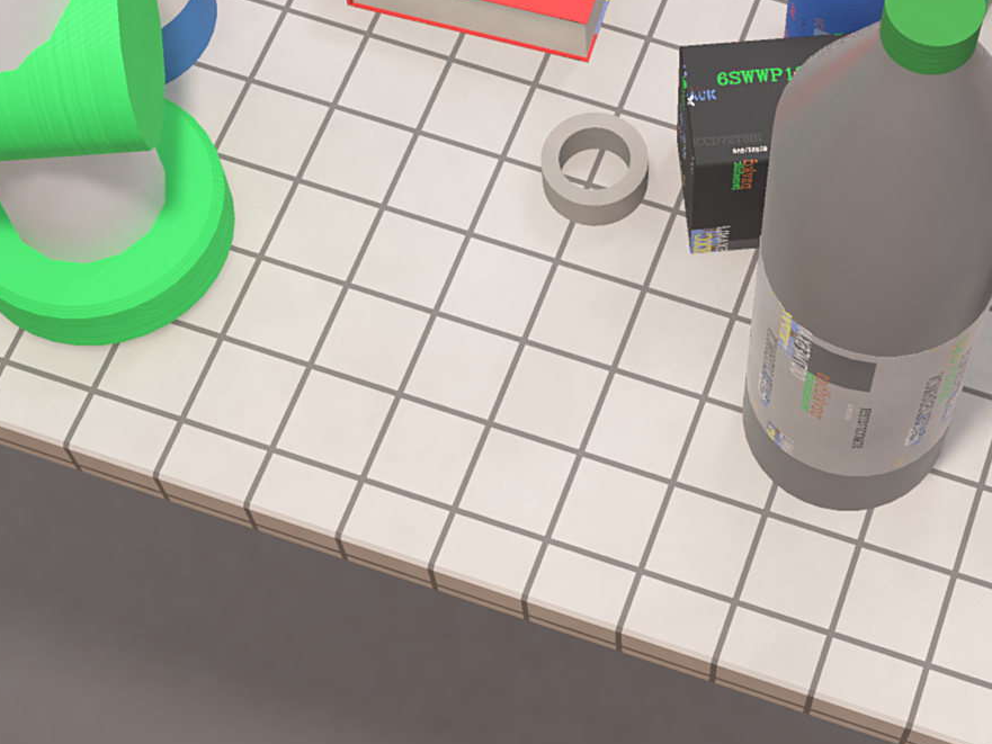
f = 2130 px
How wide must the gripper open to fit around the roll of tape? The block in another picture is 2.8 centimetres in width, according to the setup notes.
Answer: I'd say 4.7 centimetres.
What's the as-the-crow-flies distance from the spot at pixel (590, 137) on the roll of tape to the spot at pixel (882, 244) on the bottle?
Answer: roughly 30.1 centimetres
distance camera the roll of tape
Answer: It's roughly 95.9 centimetres from the lens.
